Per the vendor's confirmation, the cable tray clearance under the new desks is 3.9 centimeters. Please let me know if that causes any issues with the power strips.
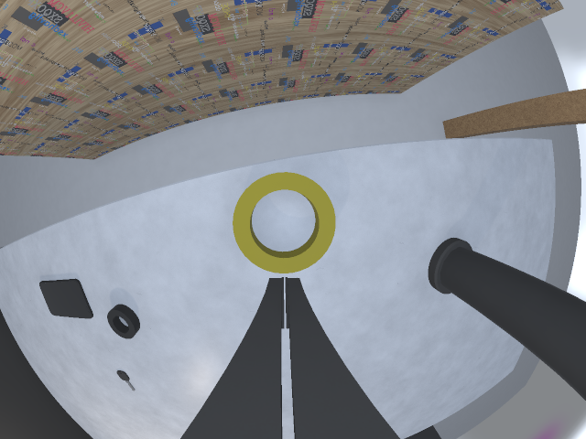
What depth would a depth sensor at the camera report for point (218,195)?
The depth is 26.1 centimeters.
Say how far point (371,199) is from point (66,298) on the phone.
53.2 centimeters
